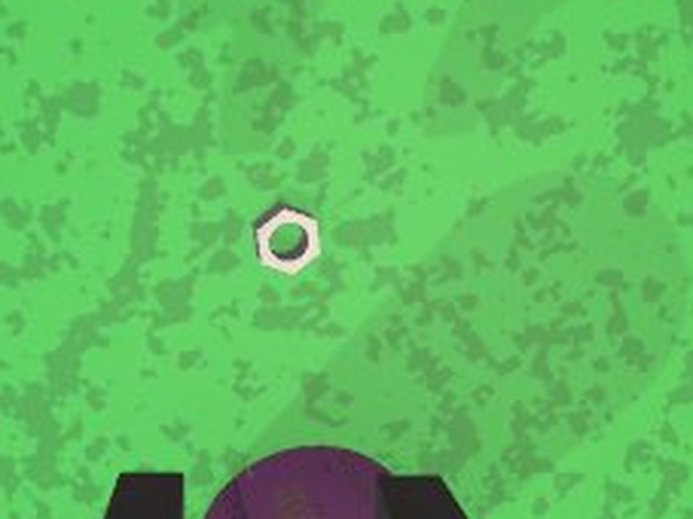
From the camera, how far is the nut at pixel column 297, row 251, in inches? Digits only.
9.3
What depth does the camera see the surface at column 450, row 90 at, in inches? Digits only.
9.4
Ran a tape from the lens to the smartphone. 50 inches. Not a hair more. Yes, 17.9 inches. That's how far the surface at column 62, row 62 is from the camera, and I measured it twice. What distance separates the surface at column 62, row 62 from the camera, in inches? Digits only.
17.9
